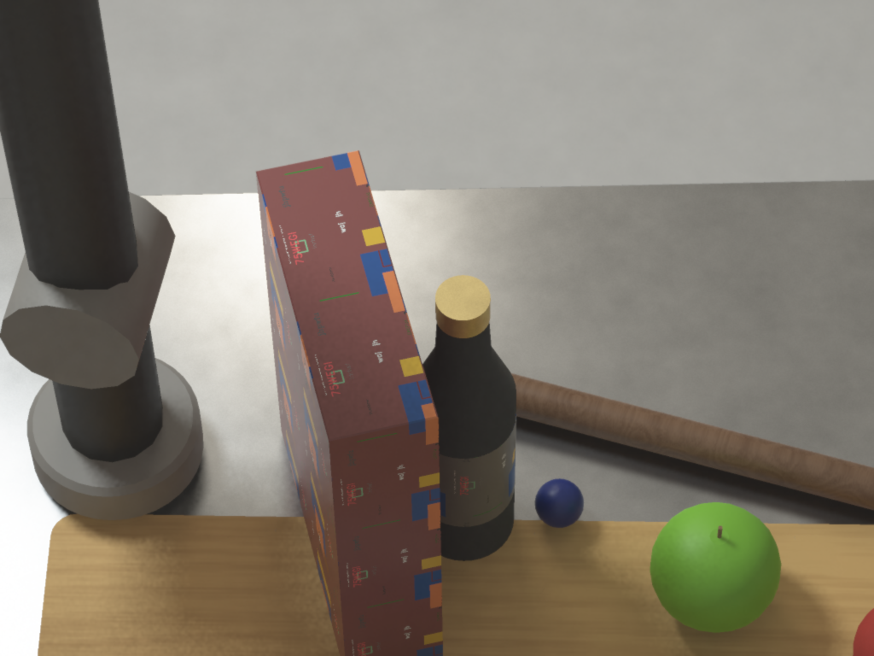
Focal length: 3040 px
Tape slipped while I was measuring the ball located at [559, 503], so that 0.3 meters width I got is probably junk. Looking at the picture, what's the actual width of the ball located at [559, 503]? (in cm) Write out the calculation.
Depth ≈ 181.5 cm
Opposite edges: (535, 503), (583, 503)
Size in the image = 583 - 535 = 48 px
Real size = depth · size in the image / focal length = 181.5 · 48 / 3040 = 2.9 cm
